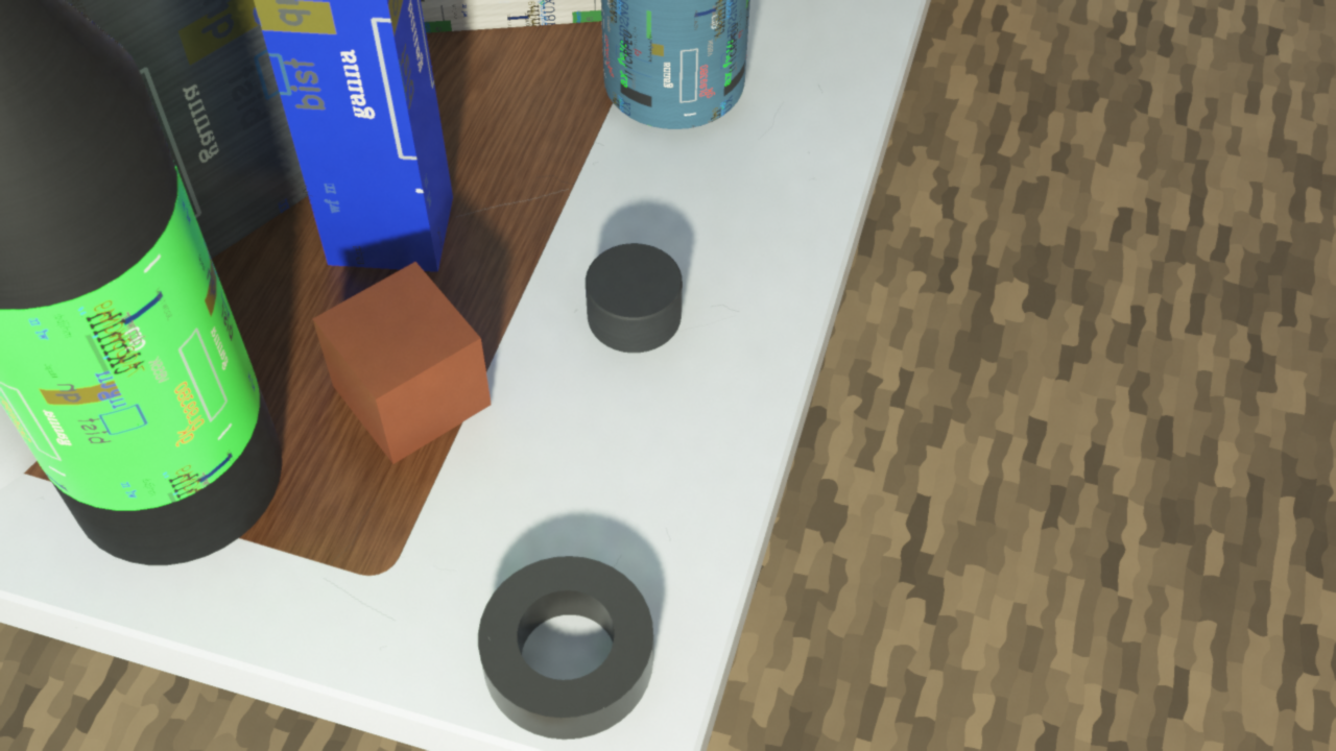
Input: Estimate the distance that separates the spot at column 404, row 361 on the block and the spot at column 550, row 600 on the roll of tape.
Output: about 9.8 centimeters
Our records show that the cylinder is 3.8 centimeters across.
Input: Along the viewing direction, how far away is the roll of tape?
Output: about 55.2 centimeters
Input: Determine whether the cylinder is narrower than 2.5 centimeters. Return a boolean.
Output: false
